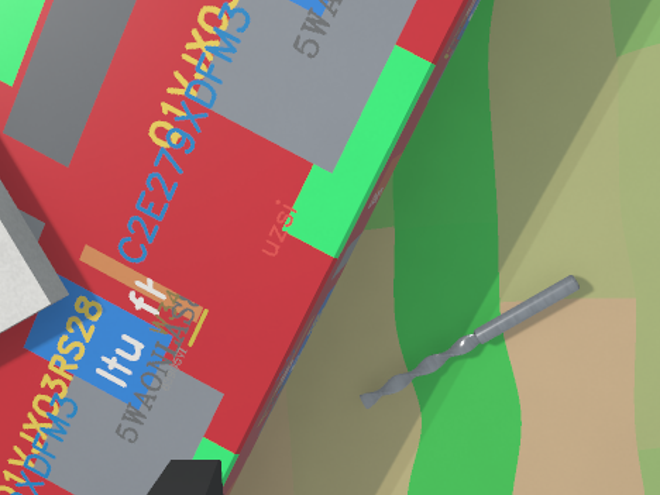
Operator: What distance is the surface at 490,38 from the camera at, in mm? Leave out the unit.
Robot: 177
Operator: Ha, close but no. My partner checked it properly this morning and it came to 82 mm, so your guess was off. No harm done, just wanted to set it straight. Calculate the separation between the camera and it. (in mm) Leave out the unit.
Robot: 82
